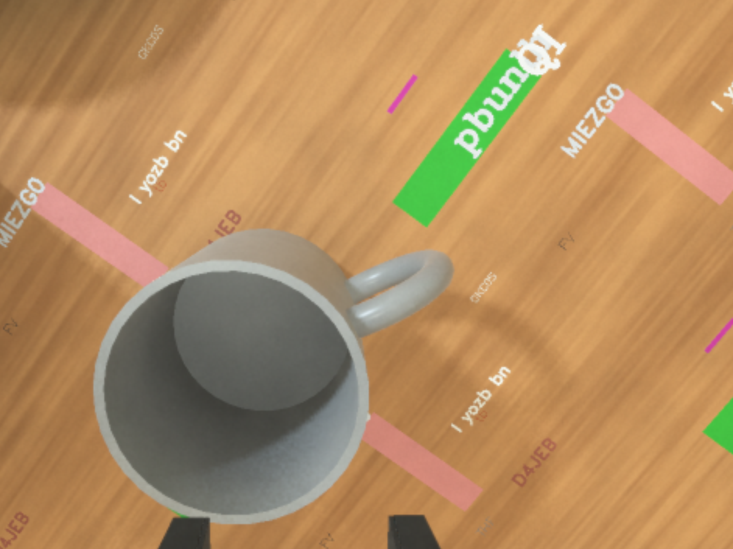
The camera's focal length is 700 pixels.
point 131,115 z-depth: 272 millimetres.
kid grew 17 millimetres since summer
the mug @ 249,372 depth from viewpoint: 286 millimetres.
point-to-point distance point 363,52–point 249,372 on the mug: 135 millimetres.
